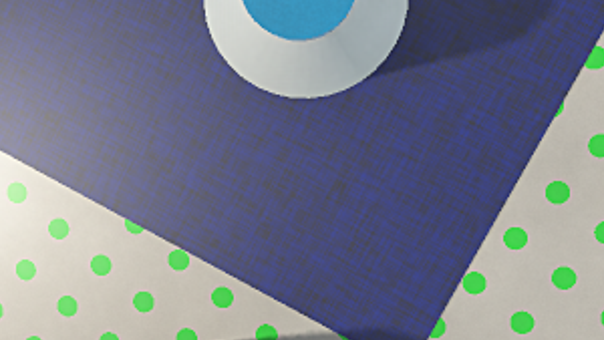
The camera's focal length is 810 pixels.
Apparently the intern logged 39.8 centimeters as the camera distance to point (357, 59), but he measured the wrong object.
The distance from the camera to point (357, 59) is 24.2 centimeters.
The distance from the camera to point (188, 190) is 37.1 centimeters.
